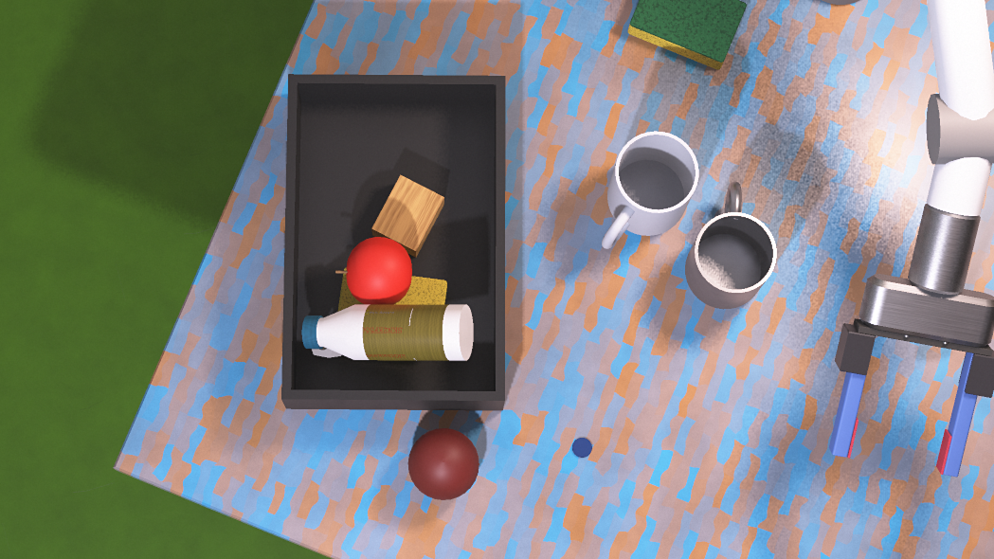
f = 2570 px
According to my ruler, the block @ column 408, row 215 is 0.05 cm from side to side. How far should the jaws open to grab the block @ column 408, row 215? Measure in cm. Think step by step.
0.05 cm can't be right, so I'll go by the picture.
Distance ≈ 238.0 cm
Edge pixels: (384, 203), (430, 228)
Size in pixels = √((430 - 384)² + (228 - 203)²) = 52 px
Actual size = distance · size in pixels / focal length = 238.0 · 52 / 2570 = 4.8 cm
